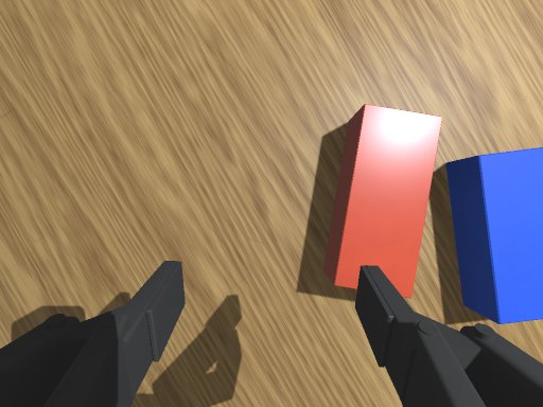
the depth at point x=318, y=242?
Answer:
23.4 centimetres
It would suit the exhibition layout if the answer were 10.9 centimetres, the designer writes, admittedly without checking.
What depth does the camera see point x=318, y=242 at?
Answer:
23.4 centimetres
